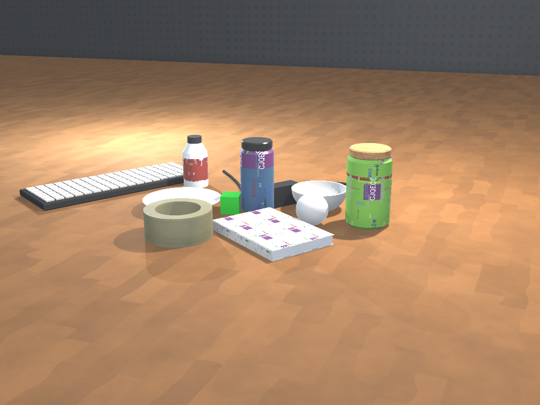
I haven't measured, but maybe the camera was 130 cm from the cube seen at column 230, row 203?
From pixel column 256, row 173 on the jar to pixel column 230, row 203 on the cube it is 7.6 cm.
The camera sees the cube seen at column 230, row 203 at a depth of 118.4 cm.
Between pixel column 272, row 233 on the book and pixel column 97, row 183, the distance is 46.9 cm.
